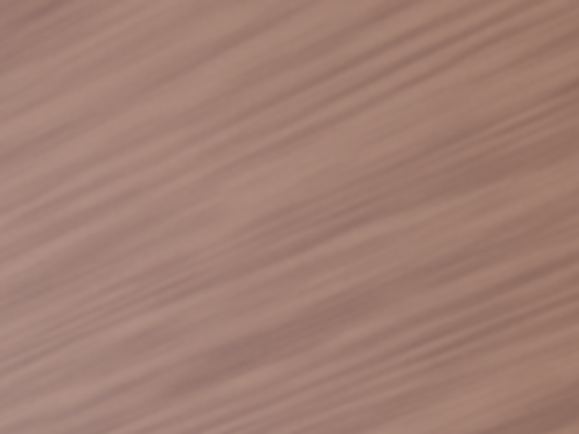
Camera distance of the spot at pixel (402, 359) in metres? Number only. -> 0.187
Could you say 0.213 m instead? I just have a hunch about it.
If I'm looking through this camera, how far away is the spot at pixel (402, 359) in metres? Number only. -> 0.187
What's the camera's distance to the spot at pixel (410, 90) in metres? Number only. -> 0.157
